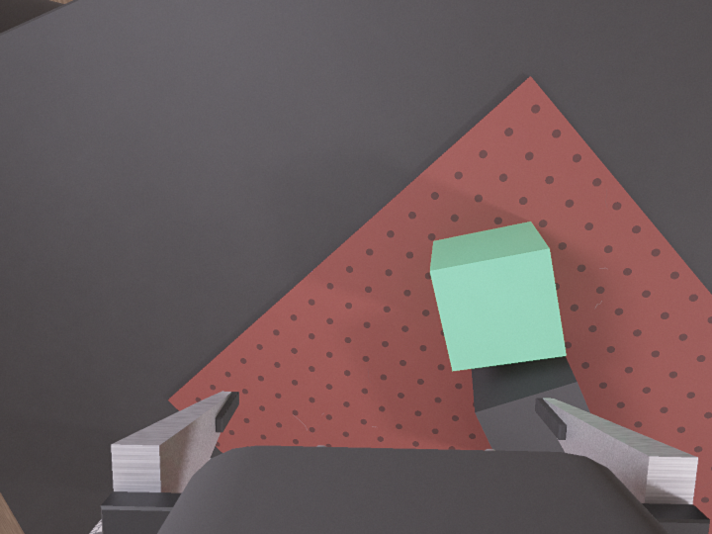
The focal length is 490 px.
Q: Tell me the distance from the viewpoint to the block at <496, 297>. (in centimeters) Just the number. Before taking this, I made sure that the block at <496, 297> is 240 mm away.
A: 24
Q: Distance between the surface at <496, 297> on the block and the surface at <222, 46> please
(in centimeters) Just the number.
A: 20.7
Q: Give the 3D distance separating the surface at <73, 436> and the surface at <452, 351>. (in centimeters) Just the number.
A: 33
